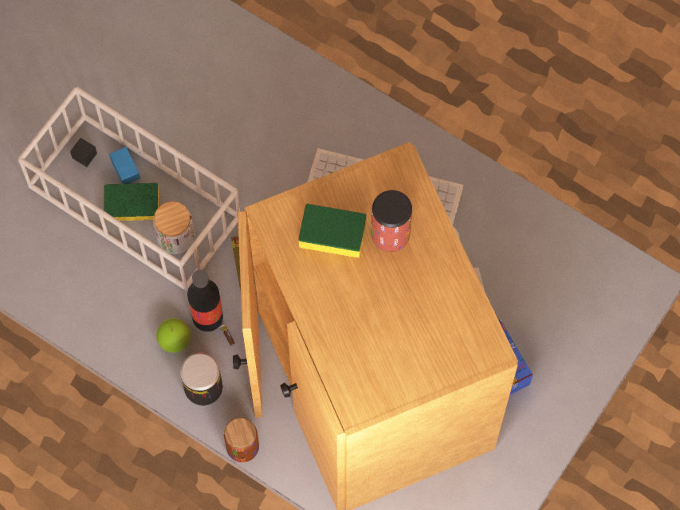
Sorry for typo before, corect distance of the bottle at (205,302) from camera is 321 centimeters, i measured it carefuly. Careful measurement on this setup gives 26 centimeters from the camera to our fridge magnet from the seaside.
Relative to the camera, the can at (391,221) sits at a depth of 280 centimeters.
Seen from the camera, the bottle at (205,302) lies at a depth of 321 centimeters.
